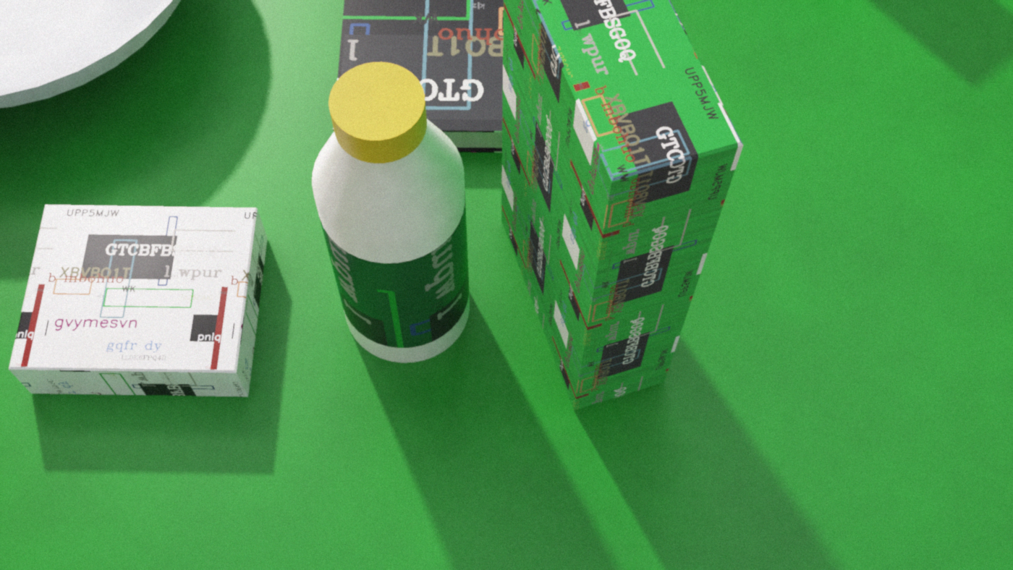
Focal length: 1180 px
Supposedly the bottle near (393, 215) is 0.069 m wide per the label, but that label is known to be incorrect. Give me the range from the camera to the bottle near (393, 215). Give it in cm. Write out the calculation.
True span ≈ 5.0 cm
Endpoints: (323, 229), (465, 194)
Apparent span = √((465 − 323)² + (229 − 194)²) = 146 px
Depth = focal length × true span / apparent span = 1180 × 5.0 / 146 = 40.4 cm
